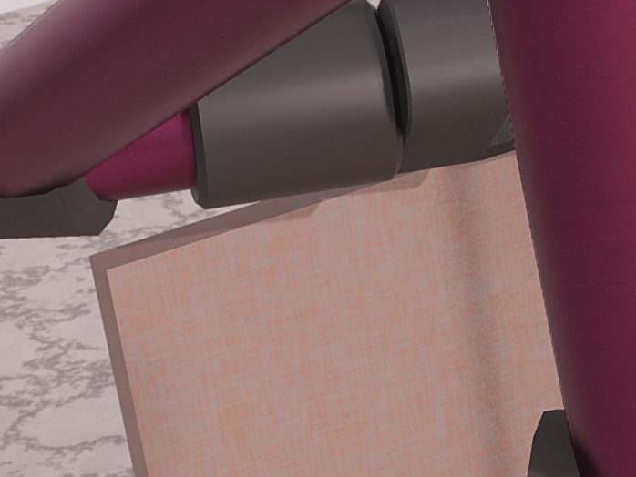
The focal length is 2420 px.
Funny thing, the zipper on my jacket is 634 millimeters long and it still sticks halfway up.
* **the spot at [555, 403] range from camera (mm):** 1042
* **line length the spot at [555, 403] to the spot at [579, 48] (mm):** 493
